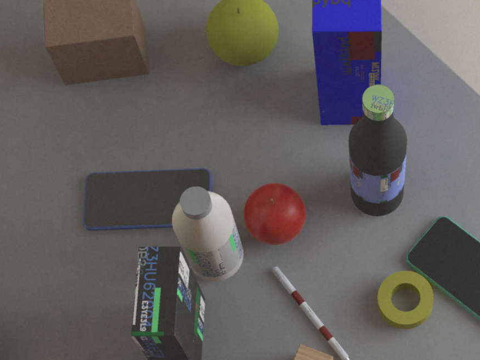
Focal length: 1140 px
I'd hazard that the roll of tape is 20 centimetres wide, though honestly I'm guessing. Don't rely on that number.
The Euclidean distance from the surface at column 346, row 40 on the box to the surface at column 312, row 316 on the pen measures 30.1 centimetres.
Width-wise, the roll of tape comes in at 5.9 centimetres.
